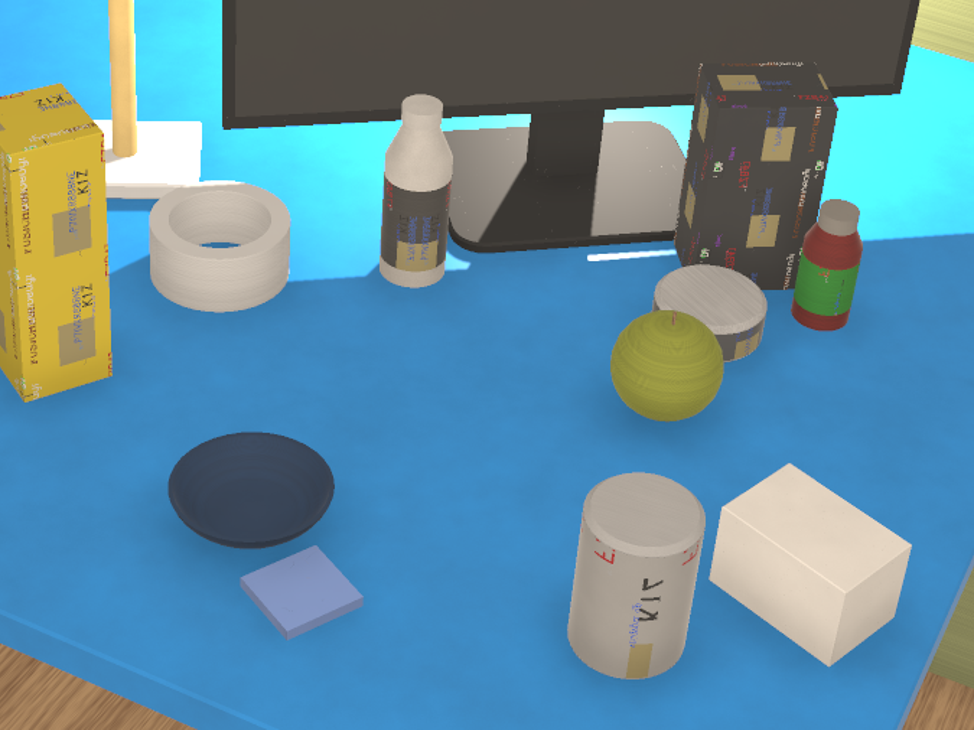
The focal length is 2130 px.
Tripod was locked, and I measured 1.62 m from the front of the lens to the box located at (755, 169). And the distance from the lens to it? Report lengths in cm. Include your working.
Depth ≈ 162.0 cm (your figure)
So the depth is 162.0 cm.
